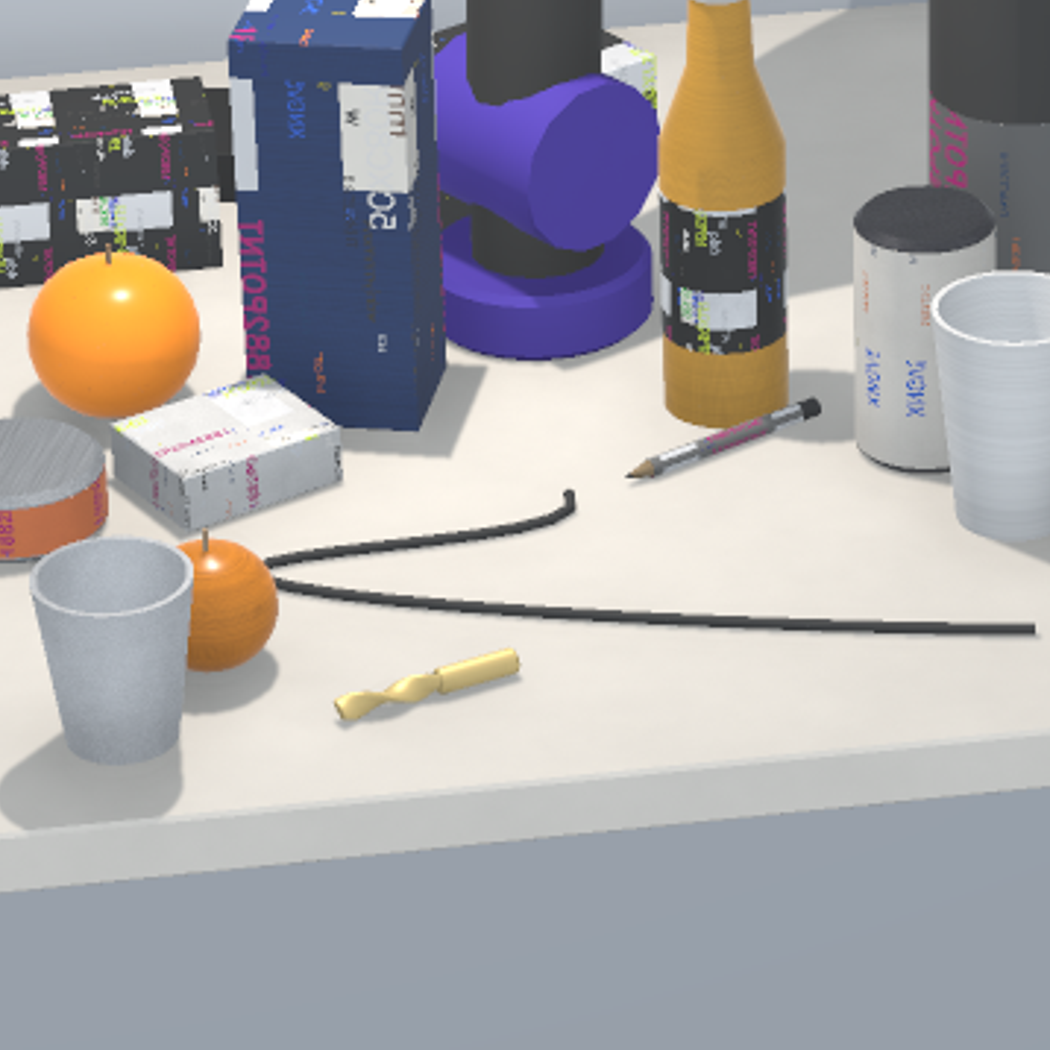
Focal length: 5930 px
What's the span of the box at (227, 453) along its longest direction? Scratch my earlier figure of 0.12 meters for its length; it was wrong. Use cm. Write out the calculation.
Distance ≈ 276.3 cm
Endpoints: (128, 485), (322, 420)
Size in pixels = √((322 − 128)² + (485 − 420)²) = 205 px
Actual size = distance × size in pixels ÷ focal length = 276.3 × 205 ÷ 5930 = 9.6 cm
